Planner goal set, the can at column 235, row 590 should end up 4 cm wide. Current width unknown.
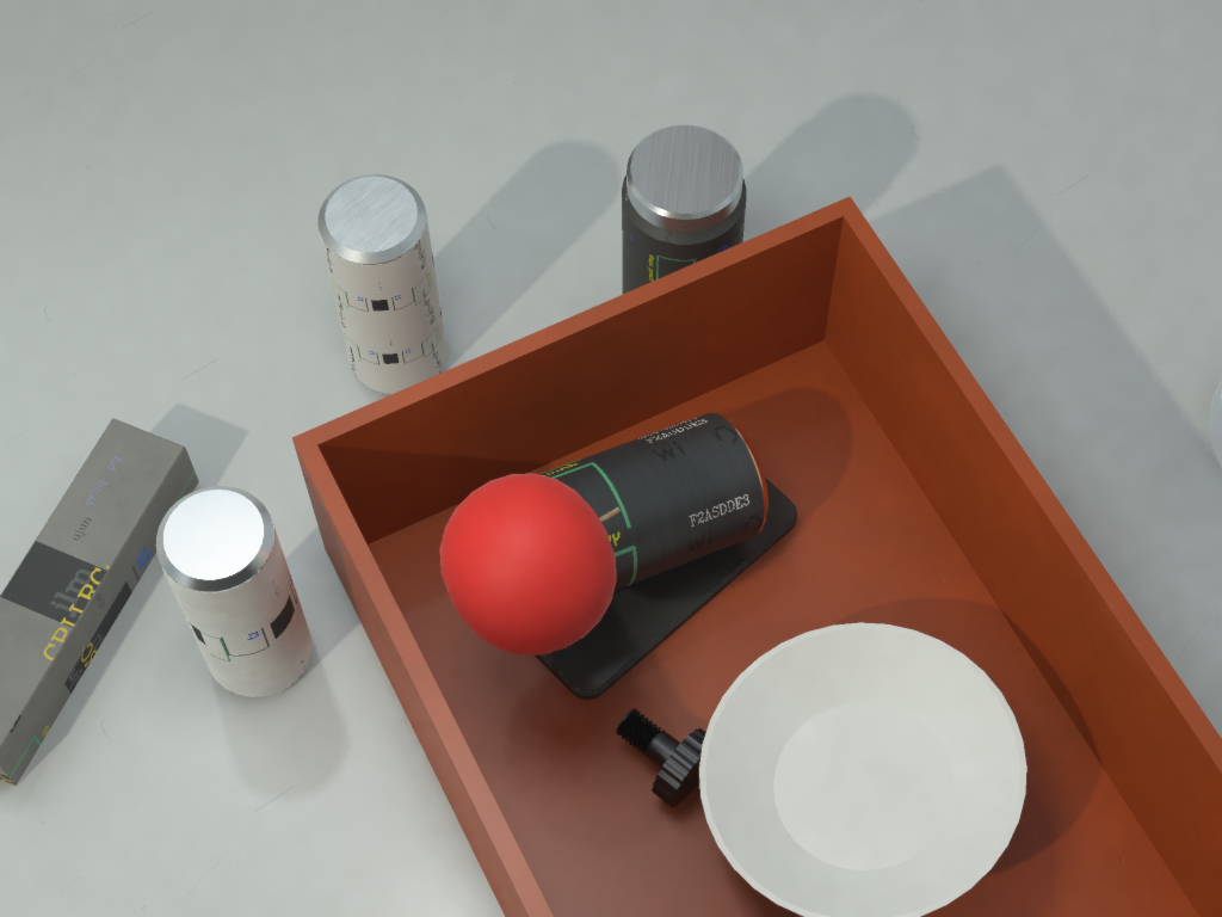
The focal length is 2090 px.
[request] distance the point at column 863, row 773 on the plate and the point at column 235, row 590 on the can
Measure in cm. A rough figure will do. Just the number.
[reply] 30
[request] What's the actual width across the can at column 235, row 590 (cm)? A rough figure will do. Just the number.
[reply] 5
